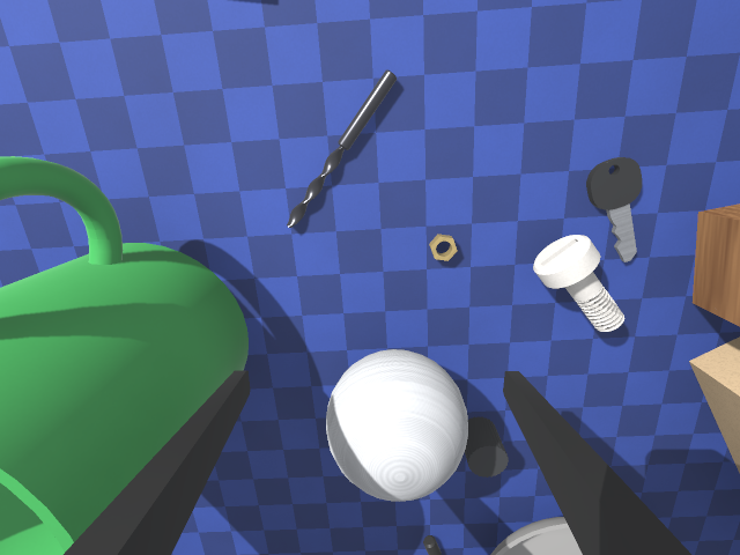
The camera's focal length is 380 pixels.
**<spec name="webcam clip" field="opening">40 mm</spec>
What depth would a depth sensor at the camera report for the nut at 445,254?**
159 mm.

